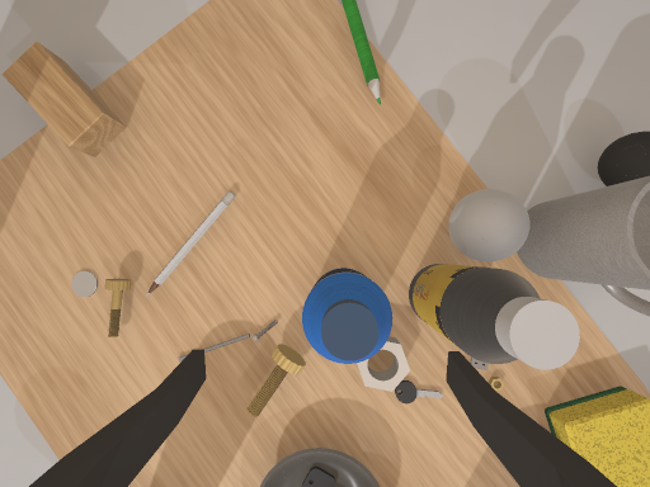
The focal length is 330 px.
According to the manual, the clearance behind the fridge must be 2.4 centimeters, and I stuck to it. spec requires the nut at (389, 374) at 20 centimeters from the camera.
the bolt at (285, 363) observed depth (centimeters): 25.7
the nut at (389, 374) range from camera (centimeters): 27.1
